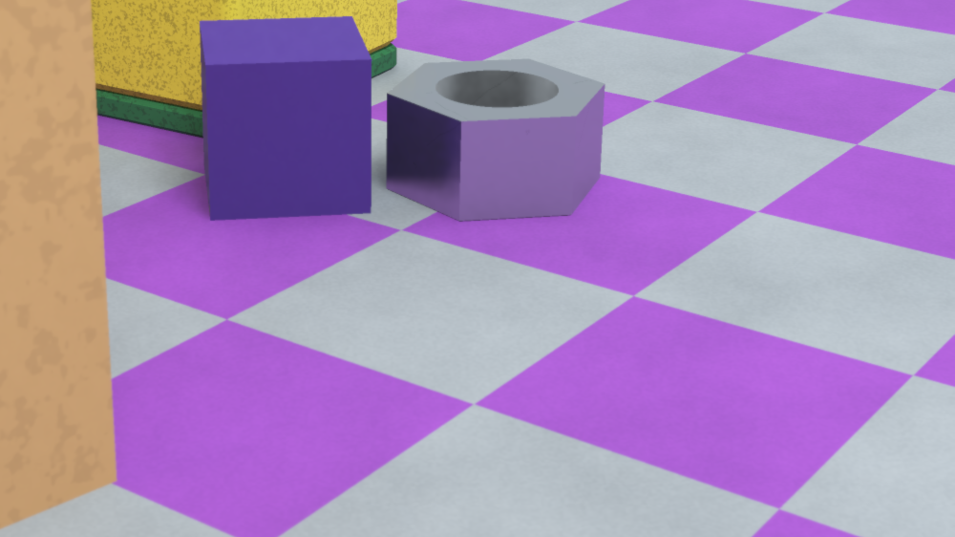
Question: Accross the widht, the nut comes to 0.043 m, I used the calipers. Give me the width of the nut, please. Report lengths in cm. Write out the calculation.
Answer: Real span: about 4.3 cm (your figure)
So the width is 4.3 cm.
